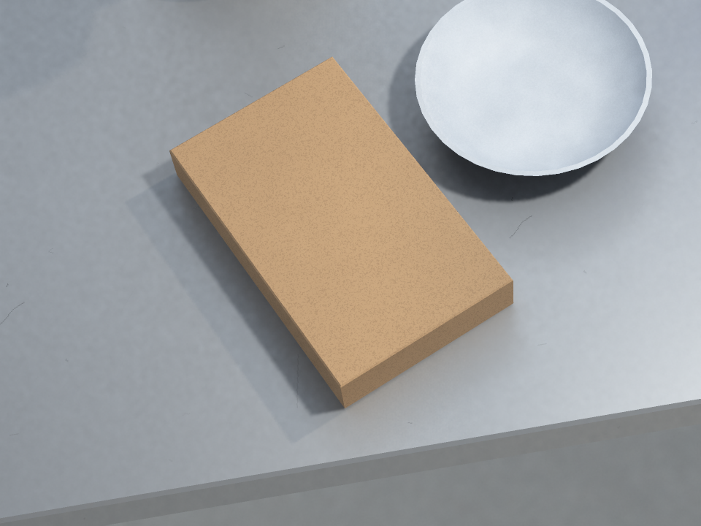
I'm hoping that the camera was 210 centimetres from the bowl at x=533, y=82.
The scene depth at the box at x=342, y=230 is 98 centimetres.
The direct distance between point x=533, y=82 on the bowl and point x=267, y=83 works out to 15 centimetres.
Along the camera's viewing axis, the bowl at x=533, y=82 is 104 centimetres out.
